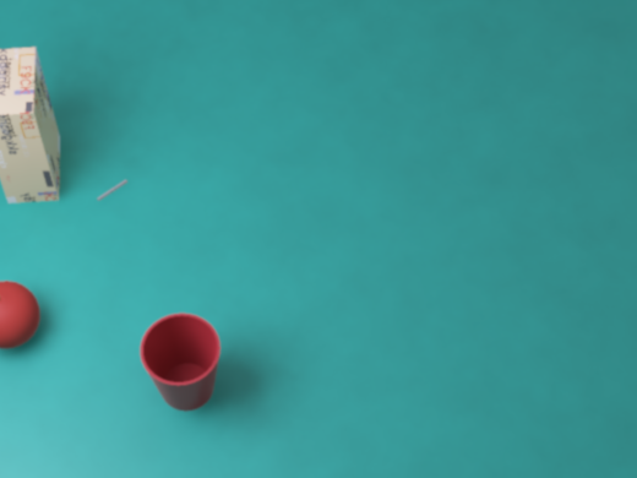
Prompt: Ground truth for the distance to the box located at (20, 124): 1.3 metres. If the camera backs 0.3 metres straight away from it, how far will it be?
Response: 1.6 metres

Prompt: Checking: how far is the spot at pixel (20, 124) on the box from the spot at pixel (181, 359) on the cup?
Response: 0.25 metres

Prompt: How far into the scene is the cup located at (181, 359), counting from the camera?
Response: 1.31 metres

